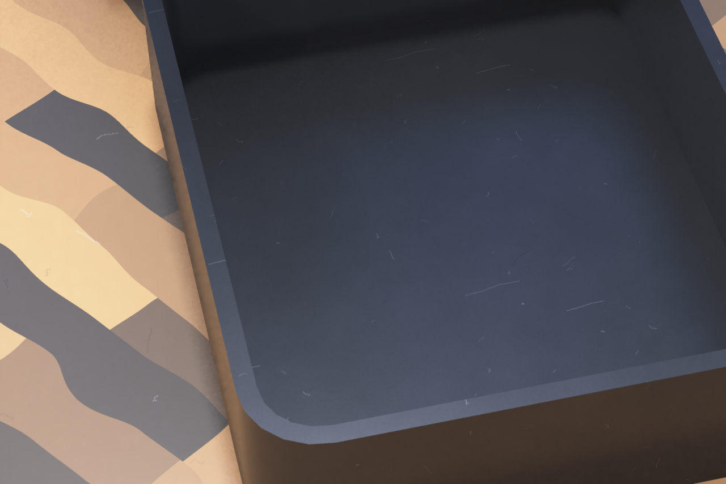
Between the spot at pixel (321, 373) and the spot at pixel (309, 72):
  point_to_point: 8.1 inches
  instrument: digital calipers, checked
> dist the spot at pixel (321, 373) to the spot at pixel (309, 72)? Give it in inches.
8.1
